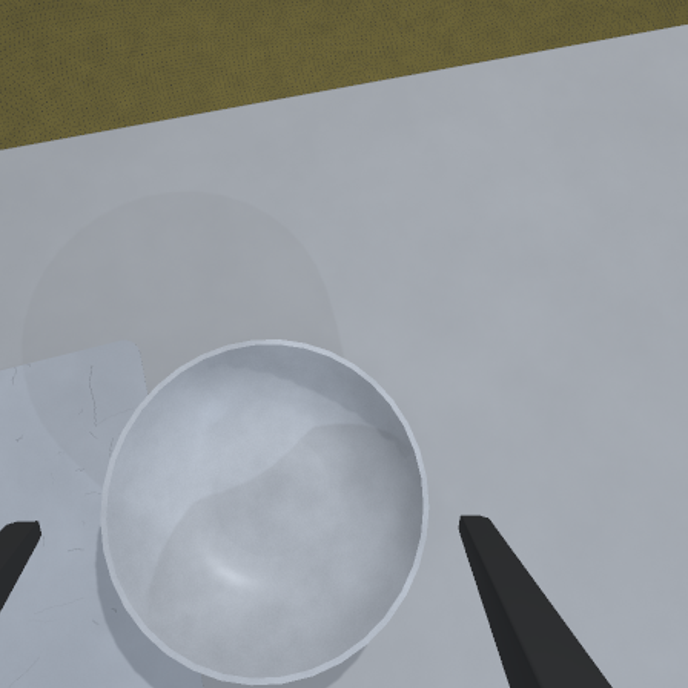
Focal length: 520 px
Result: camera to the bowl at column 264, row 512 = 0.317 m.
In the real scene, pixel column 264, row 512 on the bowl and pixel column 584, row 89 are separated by 0.39 m, point to point.
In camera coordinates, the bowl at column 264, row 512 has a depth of 0.317 m.
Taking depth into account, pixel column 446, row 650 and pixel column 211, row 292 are 0.261 m apart.
